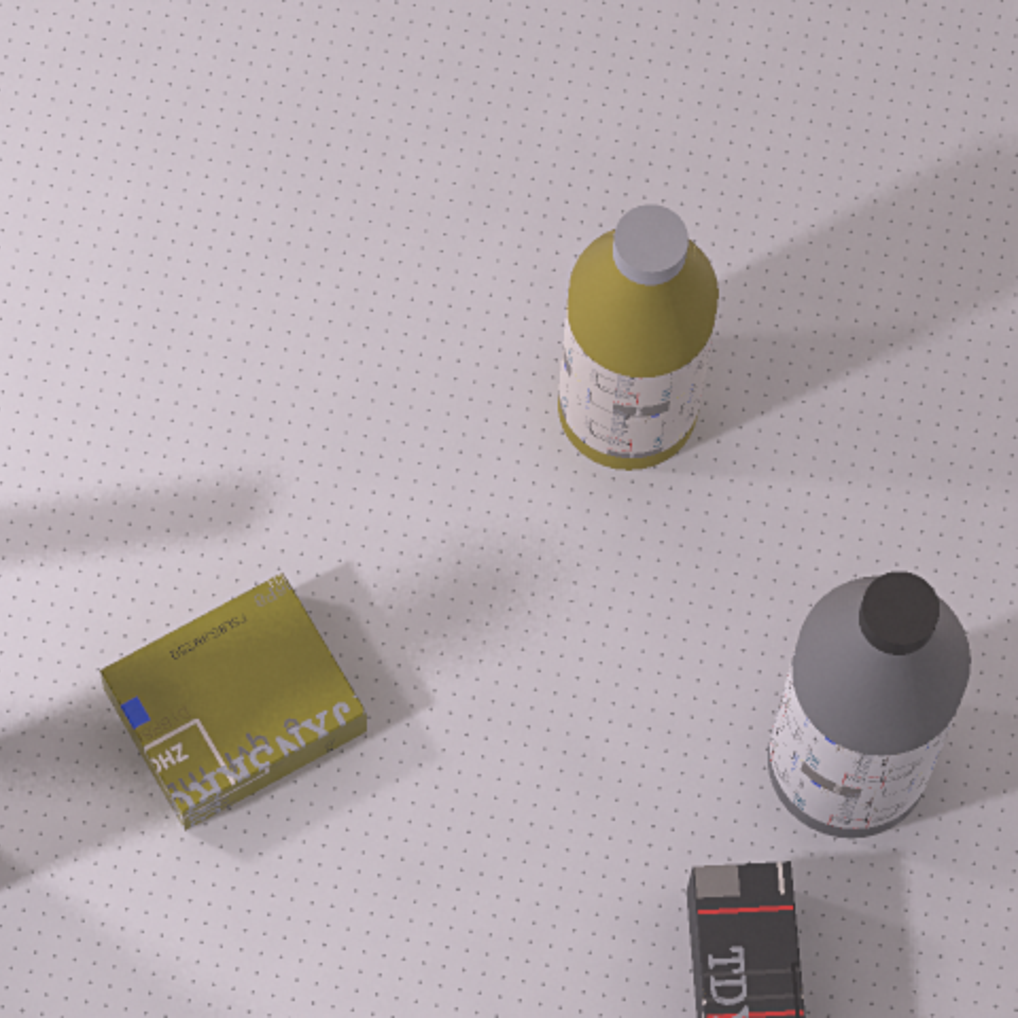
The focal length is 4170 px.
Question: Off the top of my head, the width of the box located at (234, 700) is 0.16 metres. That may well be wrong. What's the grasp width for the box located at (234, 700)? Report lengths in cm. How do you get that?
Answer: Distance from the camera: about 177.8 cm
Endpoints: (140, 751), (328, 649)
Size in the image = sqrt((328 - 140)^2 + (751 - 649)^2) = 214 px
Physical size = distance from the camera * size in the image / focal length = 177.8 * 214 / 4170 = 9.1 cm
